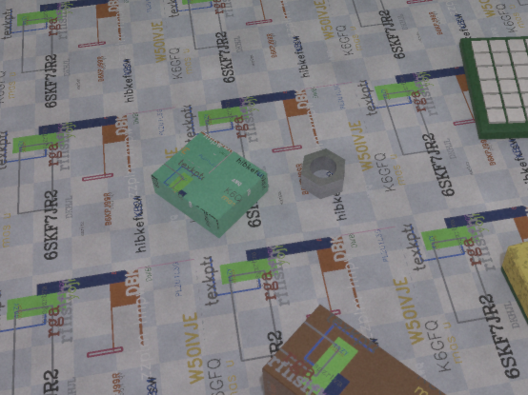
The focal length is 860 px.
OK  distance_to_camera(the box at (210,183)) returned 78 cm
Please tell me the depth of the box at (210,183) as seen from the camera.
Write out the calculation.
Distance from the camera = 78.0 cm (given)
No estimate is needed, so the answer is 78.0 cm.
